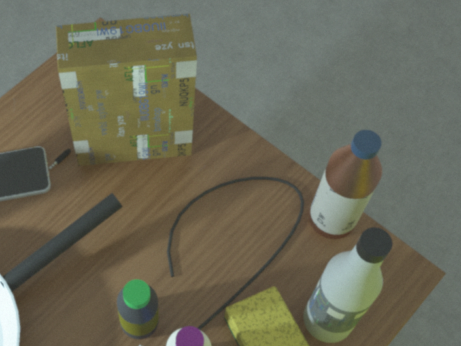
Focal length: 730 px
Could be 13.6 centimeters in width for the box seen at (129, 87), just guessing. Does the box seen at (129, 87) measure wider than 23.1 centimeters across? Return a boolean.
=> false
